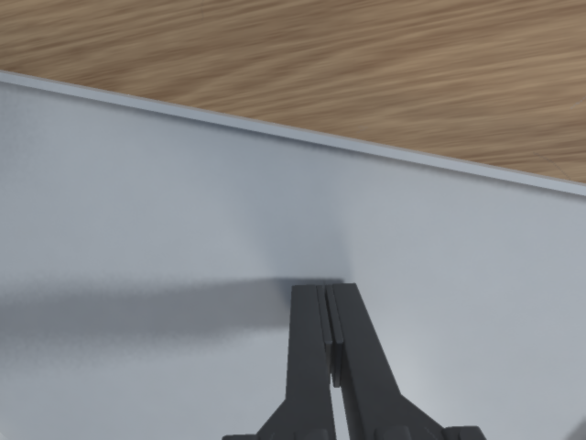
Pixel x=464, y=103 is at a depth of 3.1 inches.
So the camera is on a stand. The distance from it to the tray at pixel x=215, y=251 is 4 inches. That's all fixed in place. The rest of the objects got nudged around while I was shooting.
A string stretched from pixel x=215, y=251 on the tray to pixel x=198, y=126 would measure 1.8 inches.
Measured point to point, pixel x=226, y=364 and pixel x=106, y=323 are 2.3 inches apart.
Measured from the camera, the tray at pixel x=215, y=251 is 4 inches away.
